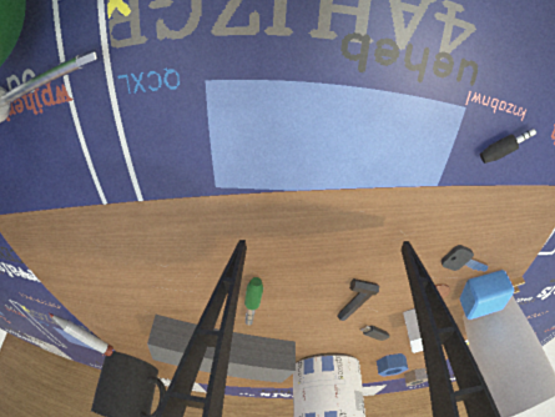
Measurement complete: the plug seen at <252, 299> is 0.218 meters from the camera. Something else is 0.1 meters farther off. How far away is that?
That comes to 0.318 meters.
